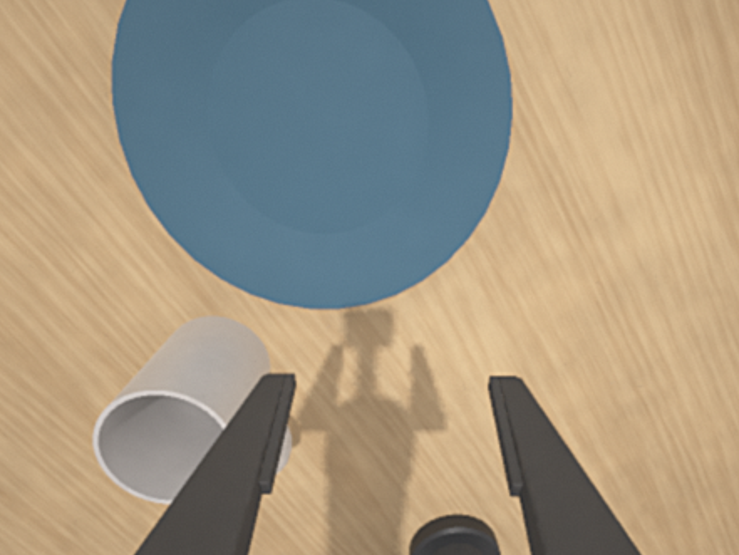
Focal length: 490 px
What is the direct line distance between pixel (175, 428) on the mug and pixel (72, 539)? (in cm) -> around 21.1 cm
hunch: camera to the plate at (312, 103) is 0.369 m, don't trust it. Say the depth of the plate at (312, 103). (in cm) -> around 34.5 cm
